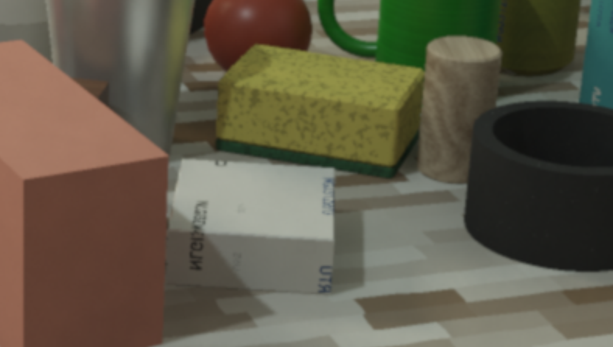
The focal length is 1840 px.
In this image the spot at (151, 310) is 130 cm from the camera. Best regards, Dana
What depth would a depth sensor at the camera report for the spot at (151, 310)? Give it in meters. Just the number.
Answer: 1.3
